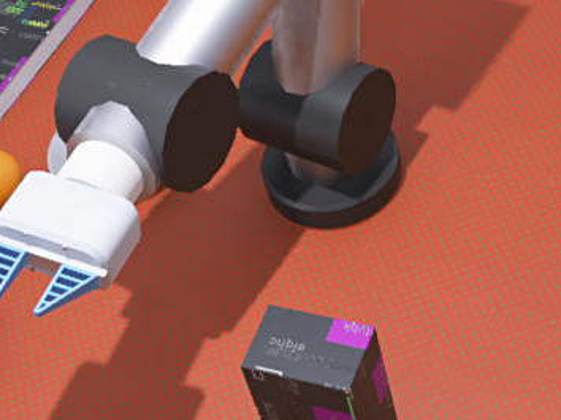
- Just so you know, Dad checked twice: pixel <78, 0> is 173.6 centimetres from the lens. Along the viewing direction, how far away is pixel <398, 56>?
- Roughly 159.8 centimetres
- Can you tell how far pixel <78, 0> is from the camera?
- 173.6 centimetres
